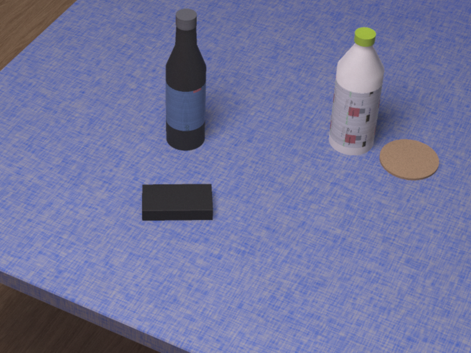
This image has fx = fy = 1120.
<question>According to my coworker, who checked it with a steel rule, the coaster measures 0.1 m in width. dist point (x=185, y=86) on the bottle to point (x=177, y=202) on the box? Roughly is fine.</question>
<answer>Straight line: 0.2 m.</answer>
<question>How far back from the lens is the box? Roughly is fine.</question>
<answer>It's 1.8 m away.</answer>
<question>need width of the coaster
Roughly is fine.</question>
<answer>0.1 m</answer>
